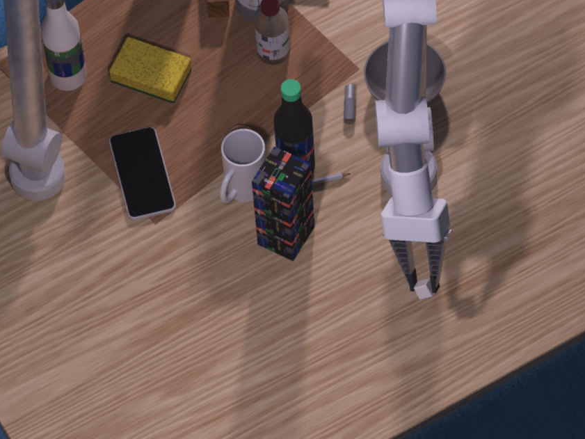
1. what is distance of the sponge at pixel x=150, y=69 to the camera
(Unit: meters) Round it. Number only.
5.2
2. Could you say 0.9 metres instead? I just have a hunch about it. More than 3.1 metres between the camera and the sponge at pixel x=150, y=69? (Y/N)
Y
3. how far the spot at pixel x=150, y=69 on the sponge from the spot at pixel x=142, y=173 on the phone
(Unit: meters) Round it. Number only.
0.2
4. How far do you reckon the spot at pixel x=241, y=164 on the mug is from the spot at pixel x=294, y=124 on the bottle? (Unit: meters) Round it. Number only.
0.2
